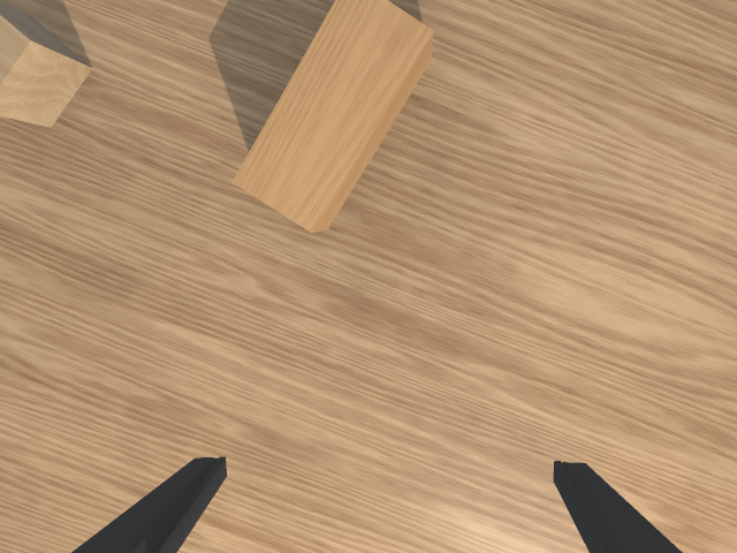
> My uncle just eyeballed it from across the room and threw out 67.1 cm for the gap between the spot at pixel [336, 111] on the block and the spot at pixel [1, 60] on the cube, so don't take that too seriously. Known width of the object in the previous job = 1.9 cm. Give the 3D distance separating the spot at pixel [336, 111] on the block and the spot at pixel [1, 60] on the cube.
13 cm
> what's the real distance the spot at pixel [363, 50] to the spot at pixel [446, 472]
19.5 cm
